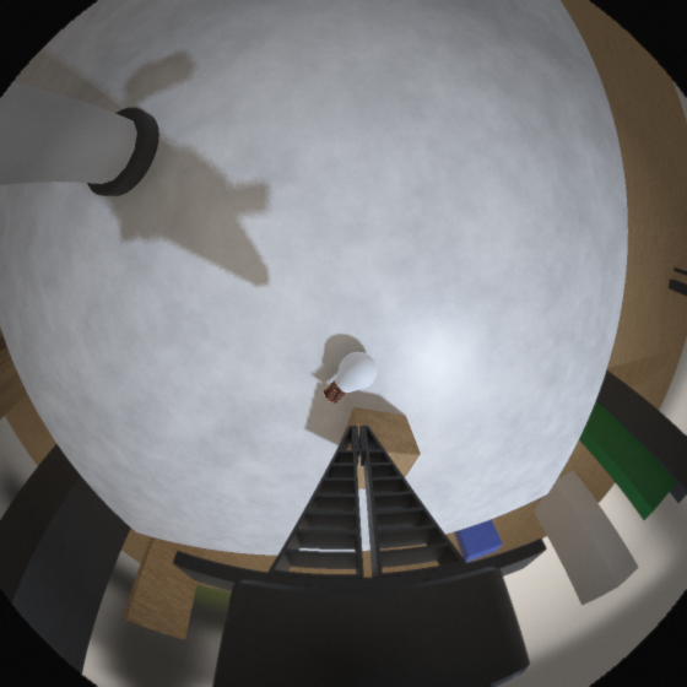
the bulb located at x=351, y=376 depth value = 0.21 metres
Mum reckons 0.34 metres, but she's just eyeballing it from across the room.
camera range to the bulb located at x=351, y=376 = 0.21 metres
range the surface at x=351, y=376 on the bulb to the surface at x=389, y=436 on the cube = 0.073 metres
